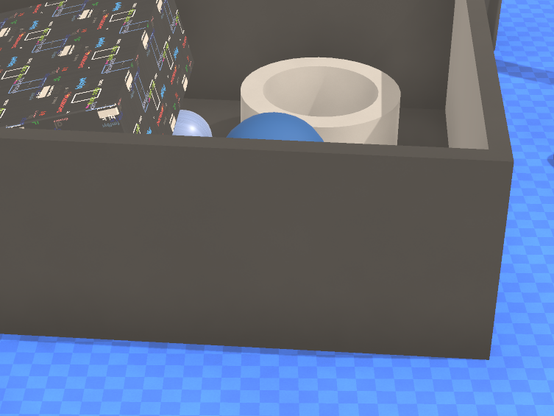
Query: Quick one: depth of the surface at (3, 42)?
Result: Approximately 824 millimeters.
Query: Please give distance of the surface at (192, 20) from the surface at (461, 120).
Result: Approximately 223 millimeters.
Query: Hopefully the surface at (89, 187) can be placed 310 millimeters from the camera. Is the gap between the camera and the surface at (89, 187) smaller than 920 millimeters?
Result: Yes.
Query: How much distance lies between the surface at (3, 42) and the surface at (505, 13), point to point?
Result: Approximately 458 millimeters.
